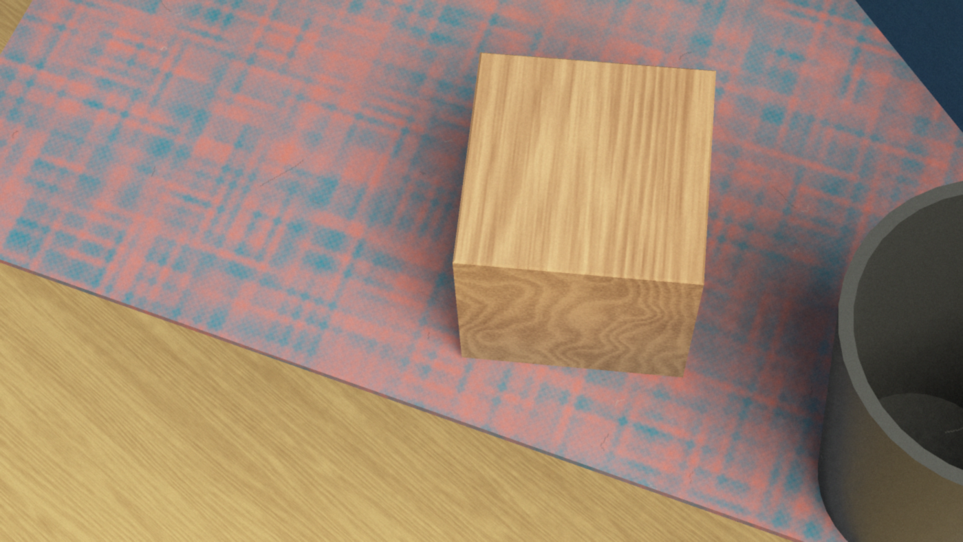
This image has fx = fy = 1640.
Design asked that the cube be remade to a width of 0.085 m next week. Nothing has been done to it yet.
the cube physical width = 0.057 m
